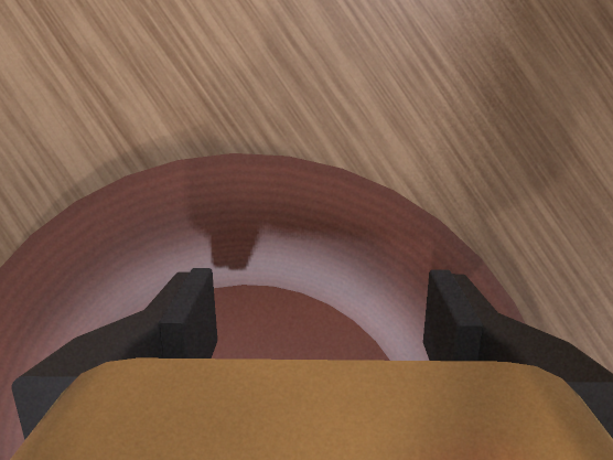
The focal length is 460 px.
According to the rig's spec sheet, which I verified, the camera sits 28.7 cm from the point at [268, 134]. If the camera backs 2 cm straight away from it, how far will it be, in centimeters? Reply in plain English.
That comes to 30.7 cm.
